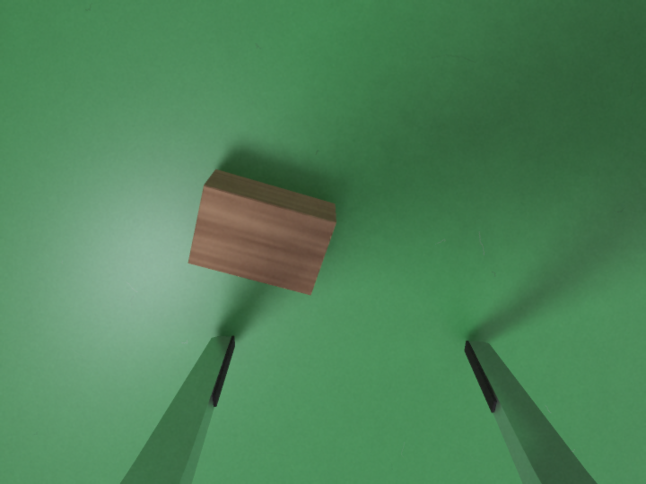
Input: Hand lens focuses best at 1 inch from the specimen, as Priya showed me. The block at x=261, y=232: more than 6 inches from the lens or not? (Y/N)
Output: N
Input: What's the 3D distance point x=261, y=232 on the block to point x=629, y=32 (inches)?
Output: Around 4 inches
